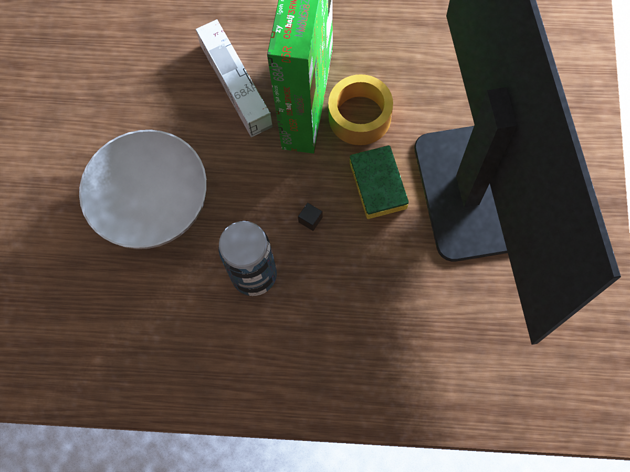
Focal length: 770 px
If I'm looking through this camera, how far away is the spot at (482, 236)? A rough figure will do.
roughly 120cm
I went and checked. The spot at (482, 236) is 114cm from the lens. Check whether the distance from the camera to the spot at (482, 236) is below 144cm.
yes
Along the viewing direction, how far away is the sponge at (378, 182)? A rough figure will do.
roughly 115cm
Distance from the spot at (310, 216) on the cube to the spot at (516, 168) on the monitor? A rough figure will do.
roughly 32cm
